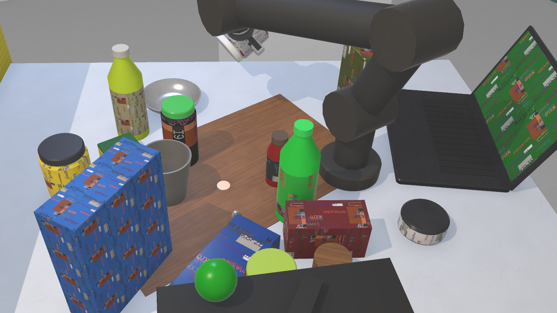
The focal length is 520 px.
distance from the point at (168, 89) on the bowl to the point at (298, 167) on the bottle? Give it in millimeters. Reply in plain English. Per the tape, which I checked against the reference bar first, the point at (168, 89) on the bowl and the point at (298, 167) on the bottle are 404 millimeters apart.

I get 404 millimetres.

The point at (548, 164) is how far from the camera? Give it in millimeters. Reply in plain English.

It's 1906 millimetres away.

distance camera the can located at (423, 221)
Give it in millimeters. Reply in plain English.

The camera is 723 millimetres from the can located at (423, 221).

